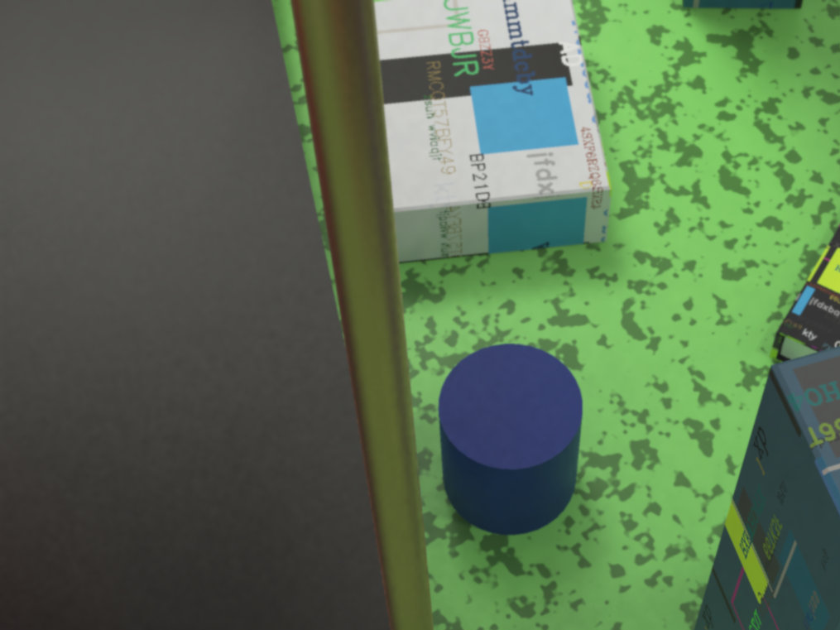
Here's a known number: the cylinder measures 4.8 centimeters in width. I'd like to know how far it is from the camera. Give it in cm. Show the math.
Physical size ≈ 4.8 cm (from the question)
Edges: (440, 439), (579, 439)
Apparent size = 579 - 440 = 139 px
Focal length ≈ 1560 px
Distance = focal length * physical size / apparent size = 1560 * 4.8 / 139 = 53.9 cm
